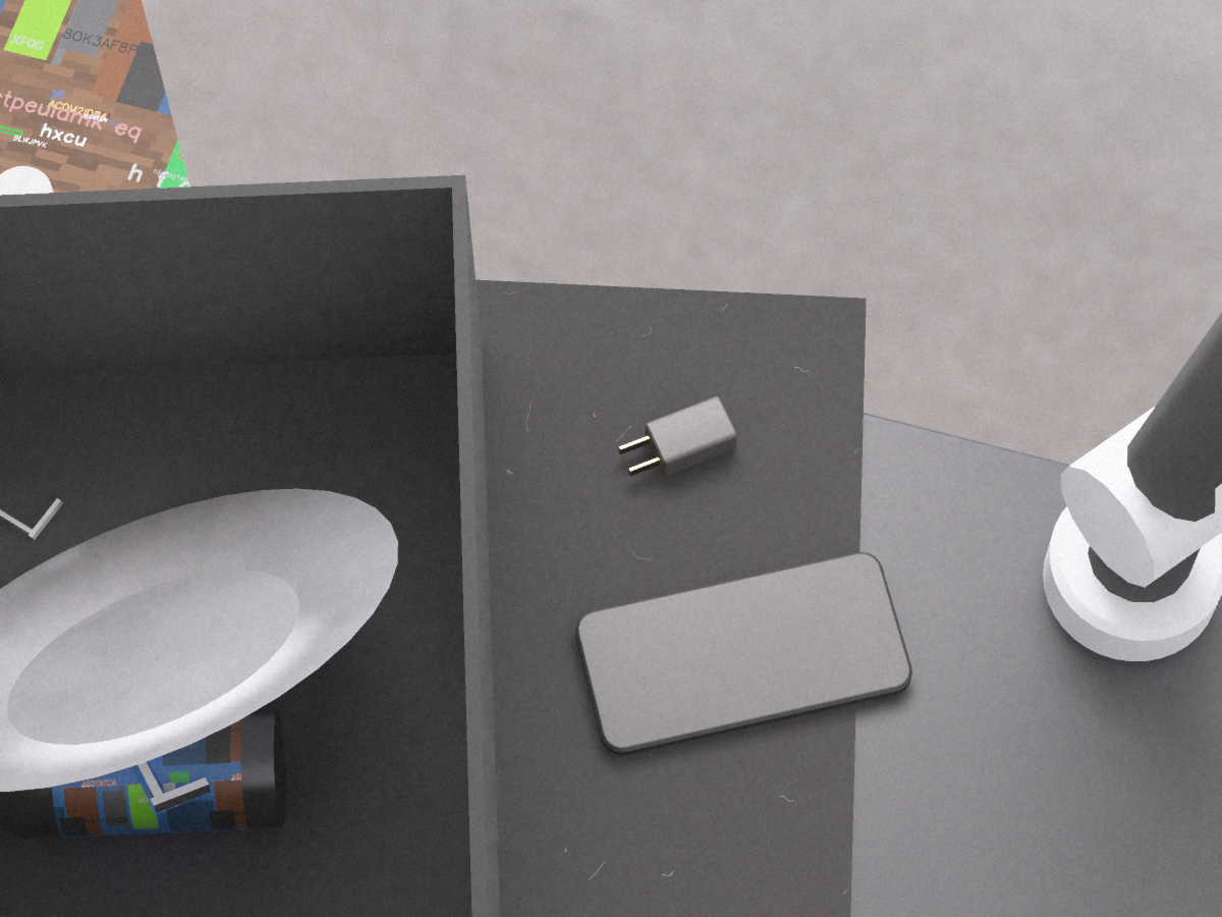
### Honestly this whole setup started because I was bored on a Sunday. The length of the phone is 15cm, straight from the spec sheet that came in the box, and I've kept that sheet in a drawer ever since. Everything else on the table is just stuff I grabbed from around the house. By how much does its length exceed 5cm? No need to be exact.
10cm

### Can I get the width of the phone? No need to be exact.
7cm

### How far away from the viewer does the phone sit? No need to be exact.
146cm

